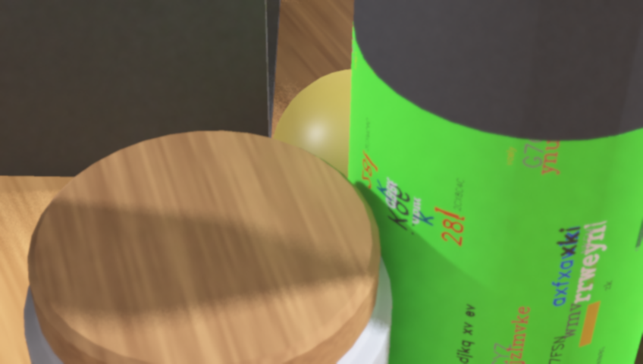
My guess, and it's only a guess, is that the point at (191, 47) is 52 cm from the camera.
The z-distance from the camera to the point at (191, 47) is 45.1 cm.
